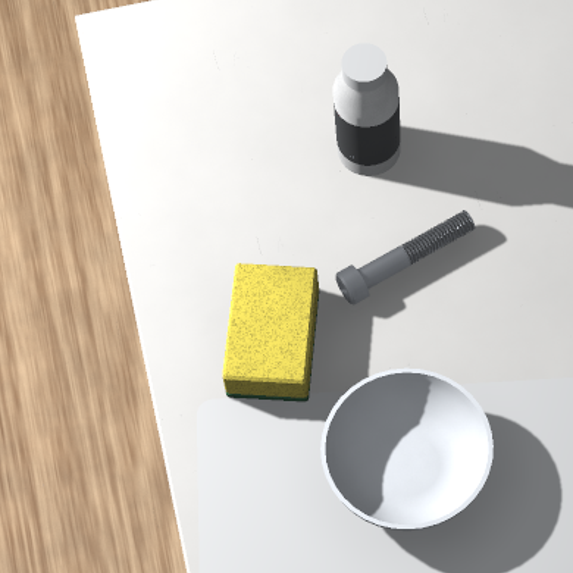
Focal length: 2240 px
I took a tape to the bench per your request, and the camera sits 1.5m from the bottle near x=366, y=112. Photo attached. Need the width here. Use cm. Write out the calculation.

Distance from the camera ≈ 150.0 cm (given)
Opposite edges: (335, 111), (398, 107)
Apparent size = √((398 - 335)² + (111 - 107)²) = 63 px
Real size = distance from the camera · apparent size / focal length = 150.0 · 63 / 2240 = 4.2 cm
